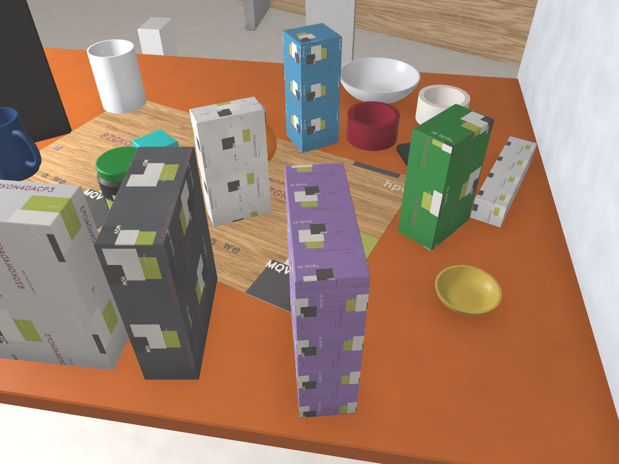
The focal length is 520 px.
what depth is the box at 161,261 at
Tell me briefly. Somewhere near 460 mm.
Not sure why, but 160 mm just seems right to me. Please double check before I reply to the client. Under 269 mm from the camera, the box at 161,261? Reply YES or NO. NO
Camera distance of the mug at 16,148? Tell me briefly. Looks like 836 mm.
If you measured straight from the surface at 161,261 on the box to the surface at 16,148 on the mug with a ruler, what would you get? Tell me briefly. 529 mm
